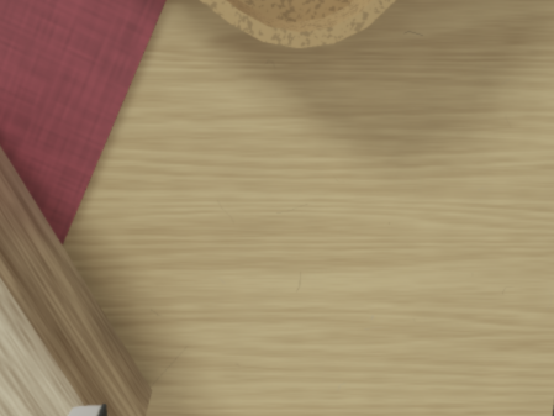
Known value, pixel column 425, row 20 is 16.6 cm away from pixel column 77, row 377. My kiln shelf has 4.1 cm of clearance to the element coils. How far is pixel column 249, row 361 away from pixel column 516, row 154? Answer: about 12.8 cm
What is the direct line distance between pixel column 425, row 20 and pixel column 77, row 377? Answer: 16.6 cm
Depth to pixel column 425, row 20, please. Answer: about 26.7 cm
